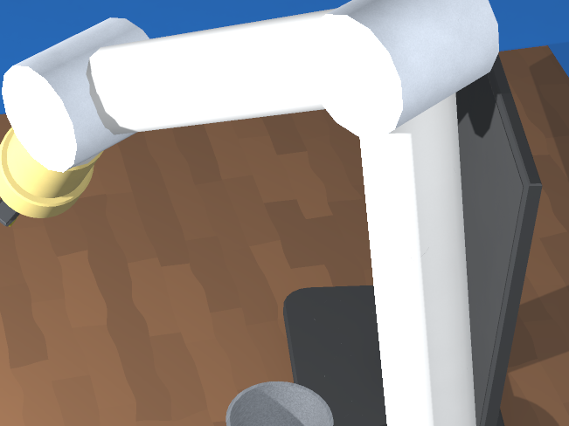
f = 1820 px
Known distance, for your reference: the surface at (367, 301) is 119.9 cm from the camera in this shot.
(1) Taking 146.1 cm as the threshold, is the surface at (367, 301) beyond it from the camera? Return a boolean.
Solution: false
